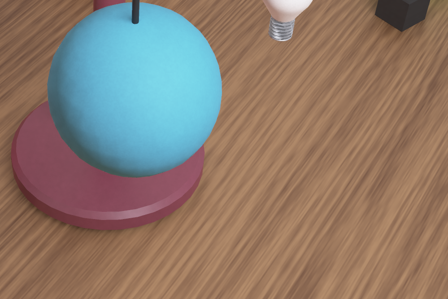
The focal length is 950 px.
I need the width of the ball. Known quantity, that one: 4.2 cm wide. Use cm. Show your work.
True size = 4.2 cm (your figure)
There's nothing to calculate: the width is 4.2 cm.
